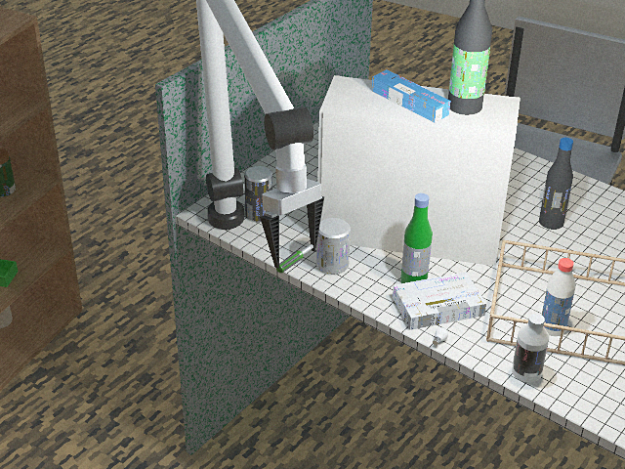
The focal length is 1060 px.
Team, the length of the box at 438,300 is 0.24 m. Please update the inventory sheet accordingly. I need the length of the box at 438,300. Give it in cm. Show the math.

Real span = 24.0 cm, as given
Answer: 24.0 cm
